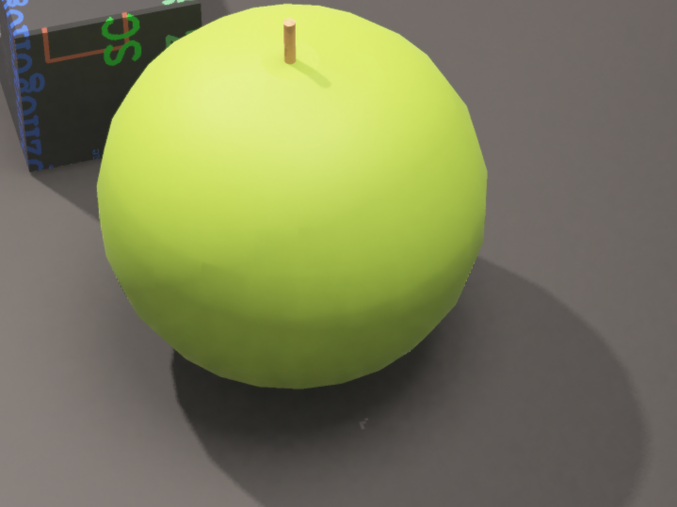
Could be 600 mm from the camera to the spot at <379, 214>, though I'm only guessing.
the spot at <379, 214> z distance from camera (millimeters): 569
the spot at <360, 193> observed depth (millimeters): 568
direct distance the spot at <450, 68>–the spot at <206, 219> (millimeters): 143
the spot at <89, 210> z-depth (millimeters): 660
